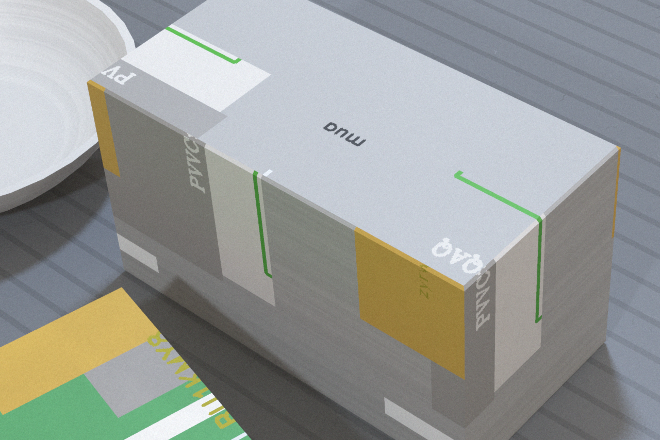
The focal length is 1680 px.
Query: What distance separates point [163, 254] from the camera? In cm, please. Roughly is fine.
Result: 49 centimetres
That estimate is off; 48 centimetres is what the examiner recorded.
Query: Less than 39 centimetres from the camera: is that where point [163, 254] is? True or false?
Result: false
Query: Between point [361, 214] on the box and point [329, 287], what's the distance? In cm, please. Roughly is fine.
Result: 3 centimetres
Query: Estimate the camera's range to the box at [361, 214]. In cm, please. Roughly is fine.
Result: 41 centimetres
